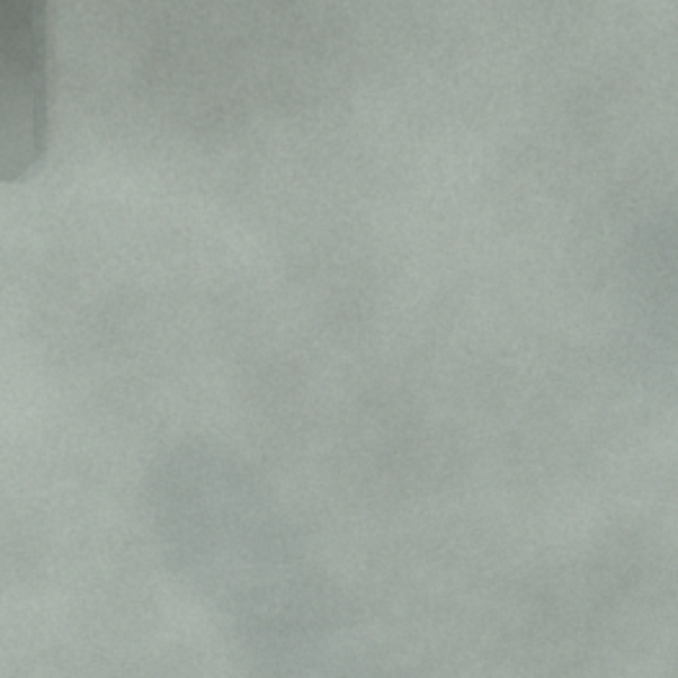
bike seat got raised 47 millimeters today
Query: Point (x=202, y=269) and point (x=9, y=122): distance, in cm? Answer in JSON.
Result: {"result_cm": 4.1}
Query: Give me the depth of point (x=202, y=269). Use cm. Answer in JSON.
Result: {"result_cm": 18.6}
